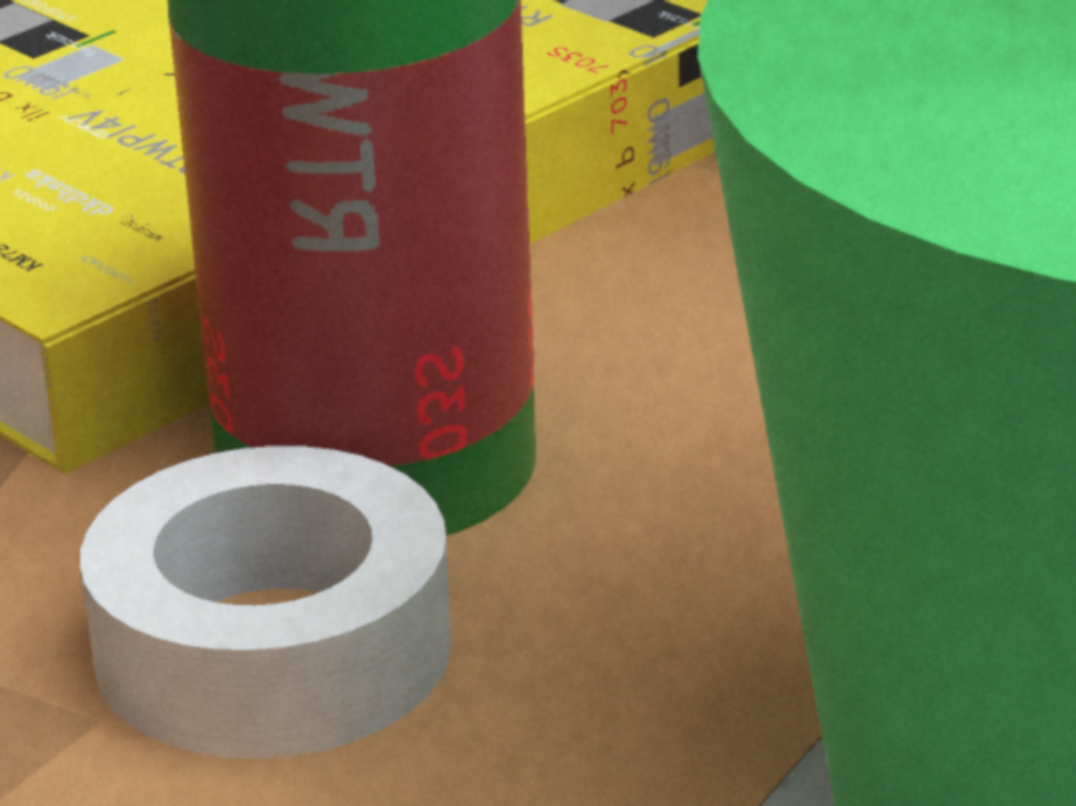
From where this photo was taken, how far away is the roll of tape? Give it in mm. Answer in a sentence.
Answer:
The camera sees the roll of tape at a depth of 420 mm.
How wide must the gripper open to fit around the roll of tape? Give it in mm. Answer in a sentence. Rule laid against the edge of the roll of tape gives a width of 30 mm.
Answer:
The roll of tape has a width of 30 mm.
